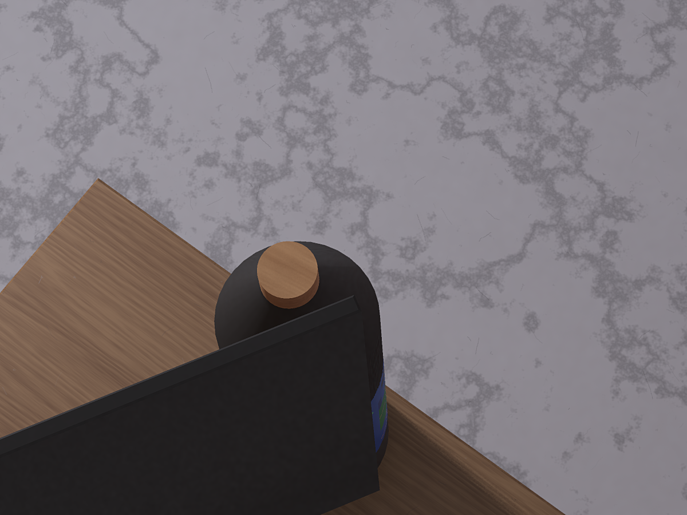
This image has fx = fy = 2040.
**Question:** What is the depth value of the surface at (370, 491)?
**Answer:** 113.6 centimetres

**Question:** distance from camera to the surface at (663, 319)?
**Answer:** 223.7 centimetres

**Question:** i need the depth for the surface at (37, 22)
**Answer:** 239 centimetres

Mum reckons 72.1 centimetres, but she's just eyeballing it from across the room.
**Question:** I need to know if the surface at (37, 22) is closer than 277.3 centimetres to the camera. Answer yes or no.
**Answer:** yes

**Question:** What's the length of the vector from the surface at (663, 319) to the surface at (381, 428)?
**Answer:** 106.2 centimetres

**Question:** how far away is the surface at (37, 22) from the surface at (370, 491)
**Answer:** 137 centimetres

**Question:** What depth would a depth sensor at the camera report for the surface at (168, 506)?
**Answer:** 99.7 centimetres

